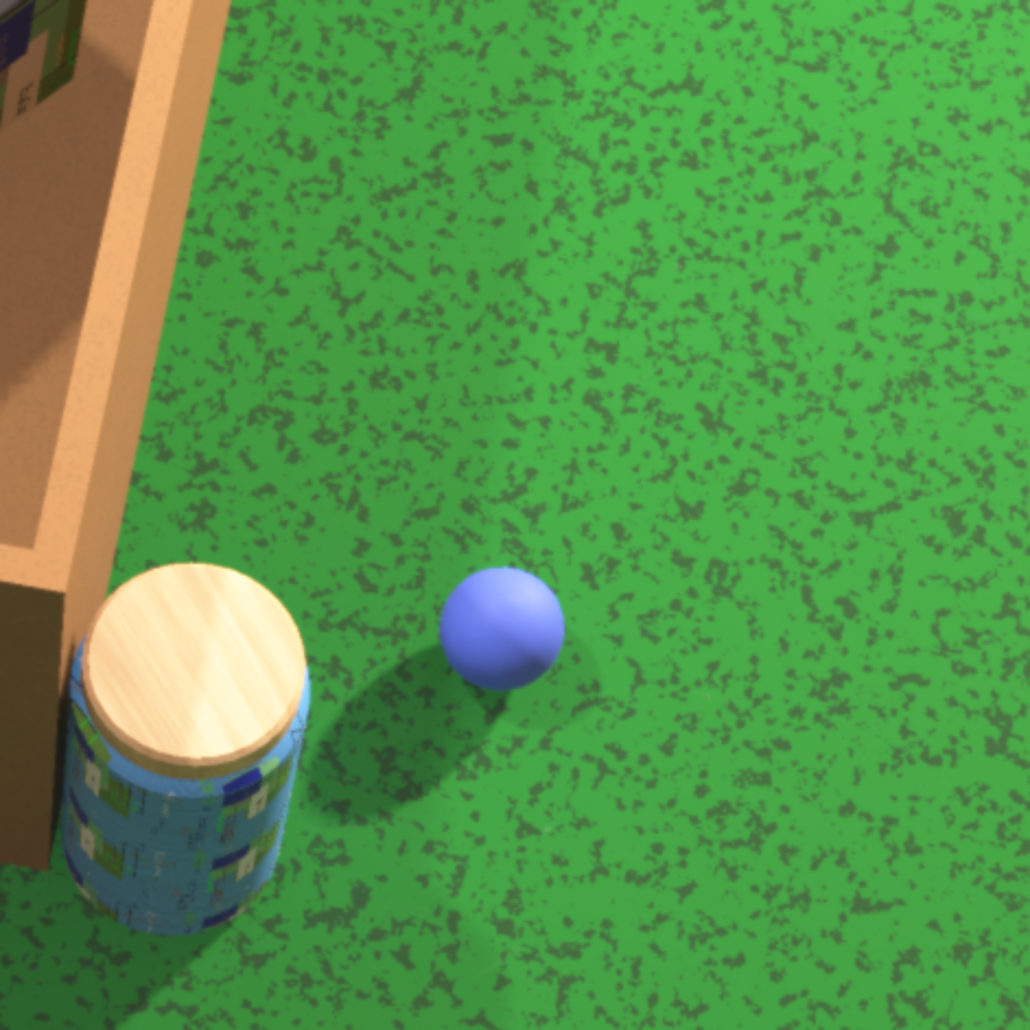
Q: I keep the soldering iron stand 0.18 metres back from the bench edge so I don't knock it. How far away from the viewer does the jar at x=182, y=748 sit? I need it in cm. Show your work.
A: True span: about 7.1 cm
Edges: (69, 737), (295, 762)
Span in pixels = sqrt((295 - 69)^2 + (762 - 737)^2) = 227 px
Focal length: about 3870 px
Depth = focal length * true span / span in pixels = 3870 * 7.1 / 227 = 121.0 cm
